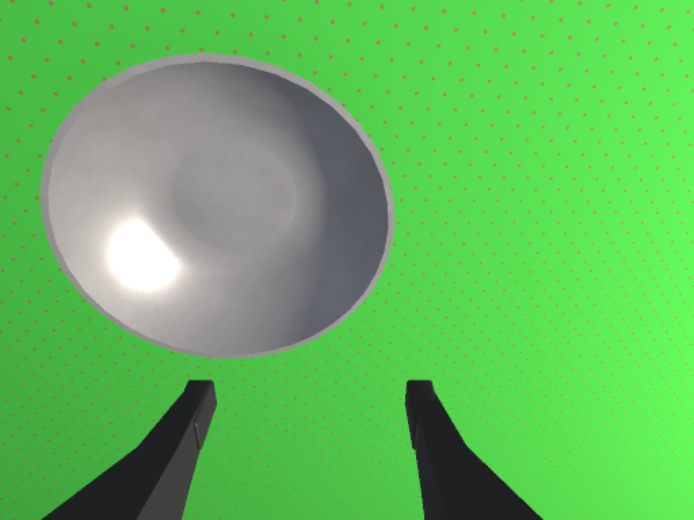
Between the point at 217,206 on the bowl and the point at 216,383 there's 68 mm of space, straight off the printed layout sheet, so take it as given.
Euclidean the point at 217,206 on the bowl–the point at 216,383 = 68 mm.
